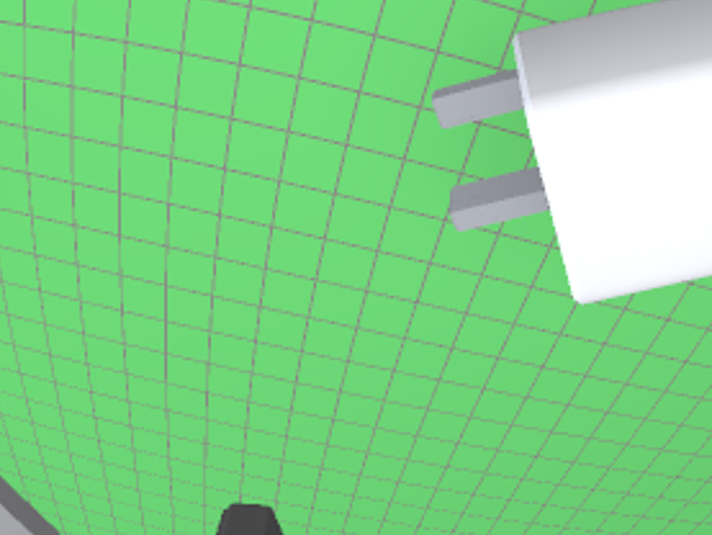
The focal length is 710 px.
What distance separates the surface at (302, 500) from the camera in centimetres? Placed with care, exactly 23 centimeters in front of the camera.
23
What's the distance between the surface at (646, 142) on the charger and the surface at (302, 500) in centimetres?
18
